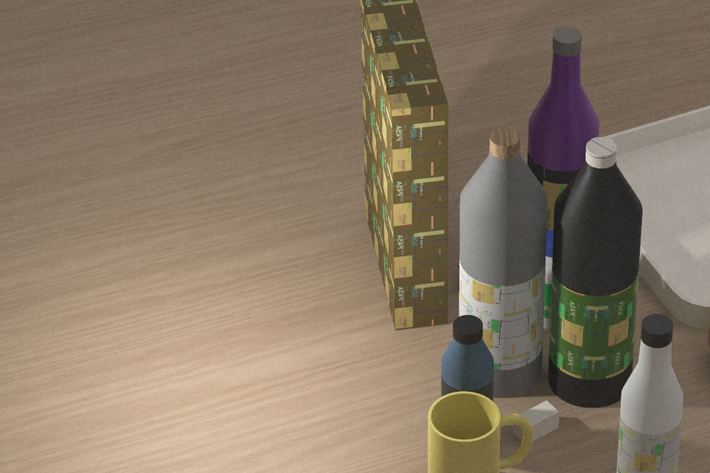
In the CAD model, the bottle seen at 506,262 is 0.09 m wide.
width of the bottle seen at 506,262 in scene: 0.09 m
